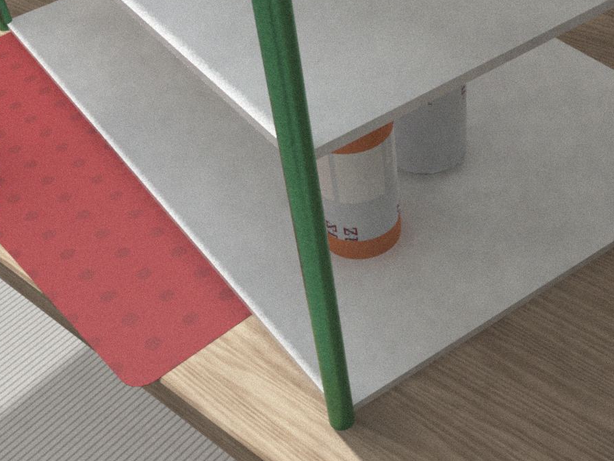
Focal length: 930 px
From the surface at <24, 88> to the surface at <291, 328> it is 34.8 centimetres.
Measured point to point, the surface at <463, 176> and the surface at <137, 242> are 20.9 centimetres apart.
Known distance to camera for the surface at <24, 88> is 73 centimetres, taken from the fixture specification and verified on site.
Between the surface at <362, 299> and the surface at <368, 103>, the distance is 17.2 centimetres.
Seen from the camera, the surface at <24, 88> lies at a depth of 73 centimetres.
